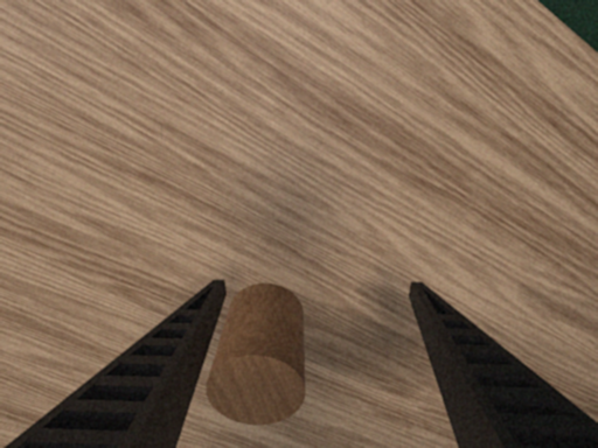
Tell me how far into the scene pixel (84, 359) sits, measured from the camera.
approx. 0.203 meters
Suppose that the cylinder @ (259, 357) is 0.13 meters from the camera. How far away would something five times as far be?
0.65 meters
